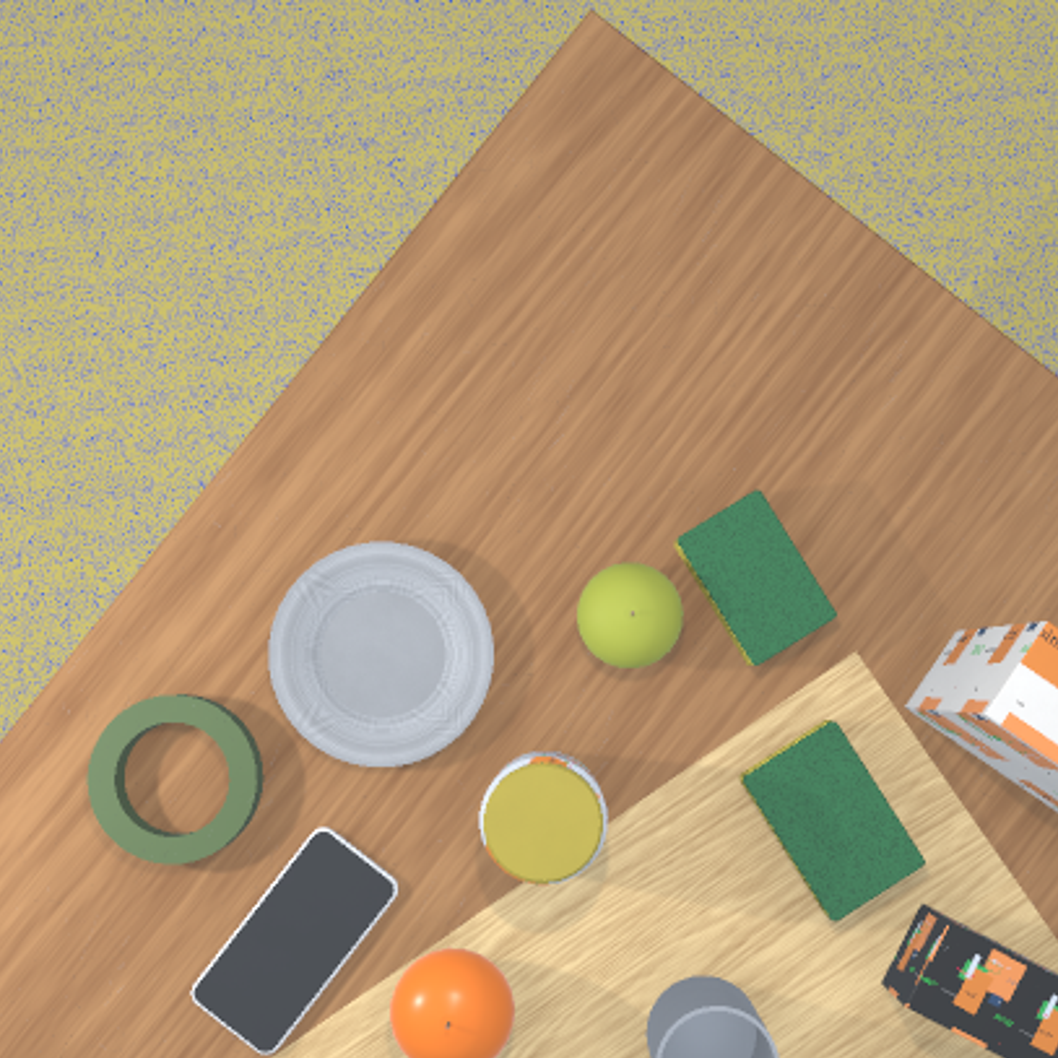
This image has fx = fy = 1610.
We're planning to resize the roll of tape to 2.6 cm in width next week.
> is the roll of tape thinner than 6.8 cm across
Nope.
